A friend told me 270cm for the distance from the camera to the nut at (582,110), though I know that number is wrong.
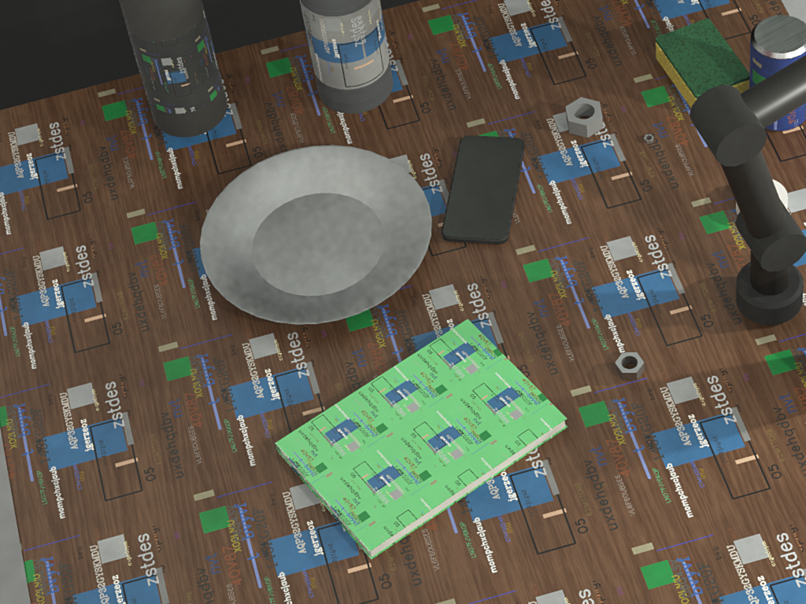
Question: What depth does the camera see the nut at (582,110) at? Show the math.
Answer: Real size: about 3.9 cm
Opposite edges: (567, 117), (602, 117)
Size in the image = 602 - 567 = 35 px
Focal length: about 2190 px
Distance from the camera = focal length * real size / size in the image = 2190 * 3.9 / 35 = 244.0 cm
